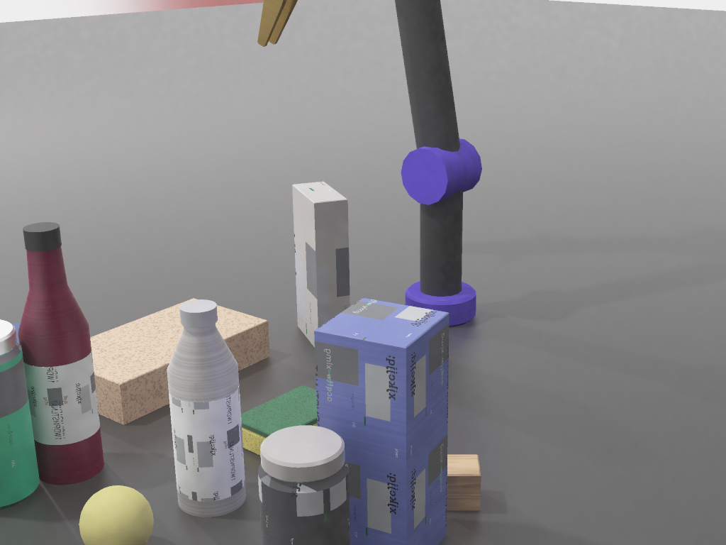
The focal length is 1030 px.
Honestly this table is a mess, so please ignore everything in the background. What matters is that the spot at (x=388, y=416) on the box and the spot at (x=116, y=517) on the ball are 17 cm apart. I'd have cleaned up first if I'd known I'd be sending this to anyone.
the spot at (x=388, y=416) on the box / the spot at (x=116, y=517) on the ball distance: 17 cm
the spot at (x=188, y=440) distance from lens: 63 cm
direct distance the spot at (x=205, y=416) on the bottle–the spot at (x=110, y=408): 18 cm
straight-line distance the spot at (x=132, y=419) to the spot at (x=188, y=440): 16 cm
